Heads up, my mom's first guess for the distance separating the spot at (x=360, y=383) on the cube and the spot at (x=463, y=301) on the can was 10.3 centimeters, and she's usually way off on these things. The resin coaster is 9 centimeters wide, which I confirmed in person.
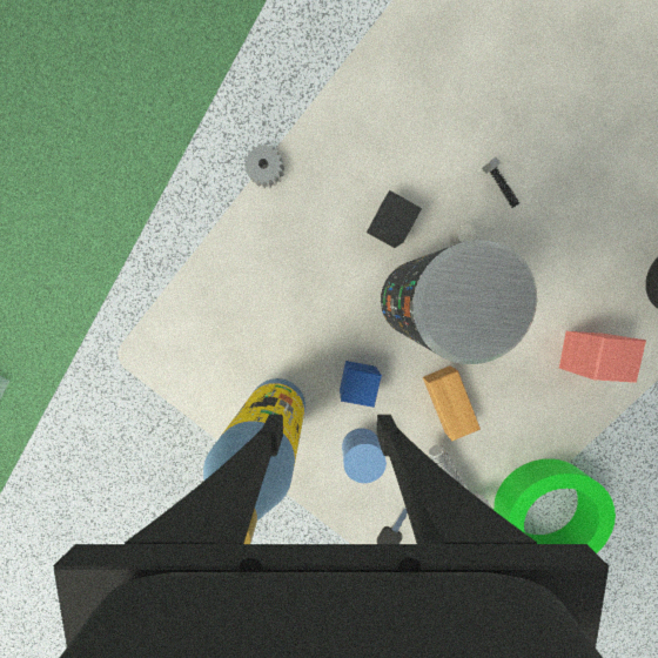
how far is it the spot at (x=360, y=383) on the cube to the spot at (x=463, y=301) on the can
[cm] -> 12.1 centimeters.
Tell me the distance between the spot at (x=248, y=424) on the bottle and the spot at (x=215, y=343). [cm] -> 11.9 centimeters.
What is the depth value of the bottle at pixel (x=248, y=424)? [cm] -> 18.1 centimeters.
